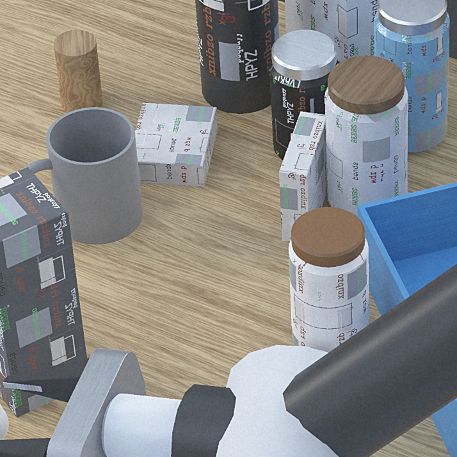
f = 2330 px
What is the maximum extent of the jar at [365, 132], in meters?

0.13

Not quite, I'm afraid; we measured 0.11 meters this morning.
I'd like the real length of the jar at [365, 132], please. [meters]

0.11

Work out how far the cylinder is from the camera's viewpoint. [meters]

1.81

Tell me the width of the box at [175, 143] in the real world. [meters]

0.06

